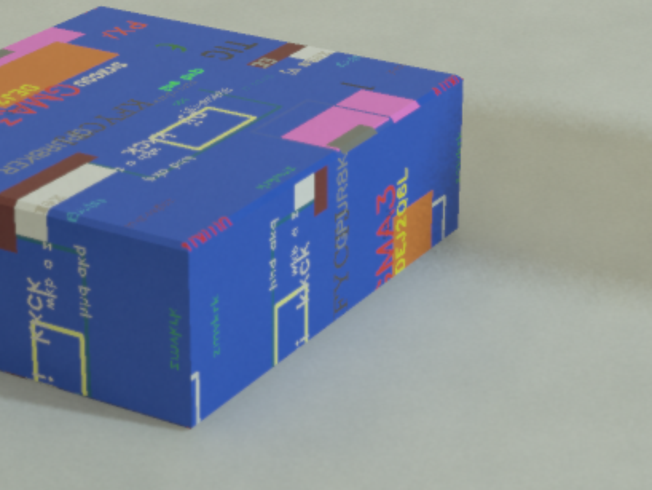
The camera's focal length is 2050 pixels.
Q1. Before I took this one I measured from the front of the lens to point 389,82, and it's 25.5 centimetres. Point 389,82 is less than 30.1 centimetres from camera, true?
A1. Yep.

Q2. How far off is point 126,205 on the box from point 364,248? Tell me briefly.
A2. Straight-line distance, point 126,205 on the box to point 364,248: 3.6 centimetres.

